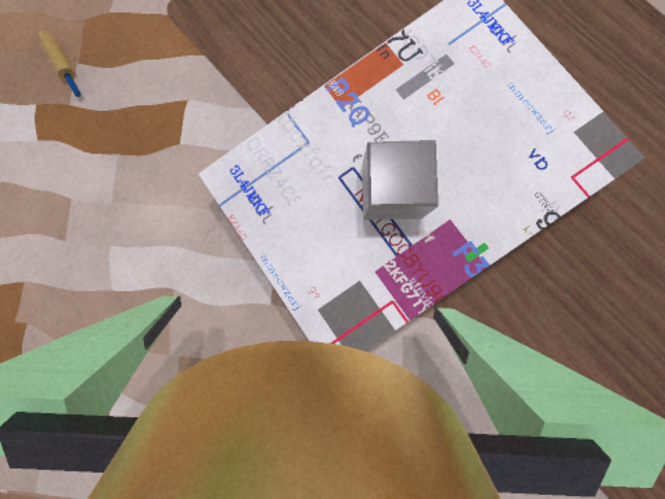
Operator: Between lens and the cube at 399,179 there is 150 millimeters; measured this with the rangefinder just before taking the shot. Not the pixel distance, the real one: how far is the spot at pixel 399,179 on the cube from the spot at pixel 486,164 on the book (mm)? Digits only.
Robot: 63
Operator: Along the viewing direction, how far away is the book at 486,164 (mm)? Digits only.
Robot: 182
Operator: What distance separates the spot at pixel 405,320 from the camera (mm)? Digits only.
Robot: 174
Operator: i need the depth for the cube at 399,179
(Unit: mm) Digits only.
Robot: 150
